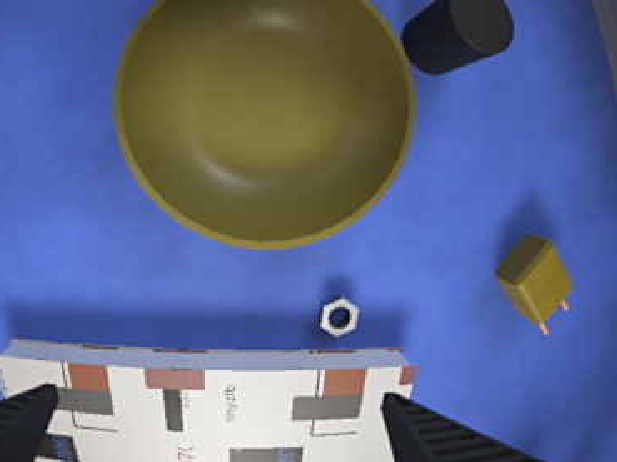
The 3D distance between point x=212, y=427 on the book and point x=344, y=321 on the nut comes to 78 mm.
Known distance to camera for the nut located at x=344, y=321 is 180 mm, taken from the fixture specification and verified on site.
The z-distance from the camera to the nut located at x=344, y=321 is 180 mm.
